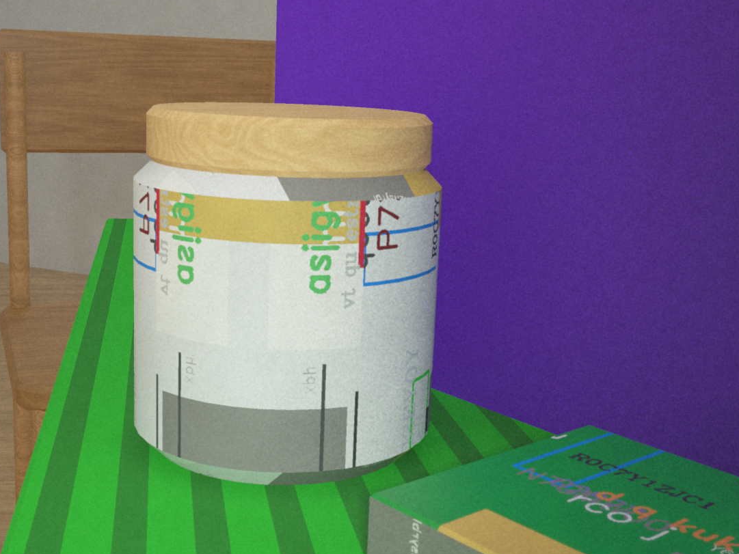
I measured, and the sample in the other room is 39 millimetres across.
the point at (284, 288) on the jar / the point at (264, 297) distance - 5 millimetres
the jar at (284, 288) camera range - 266 millimetres
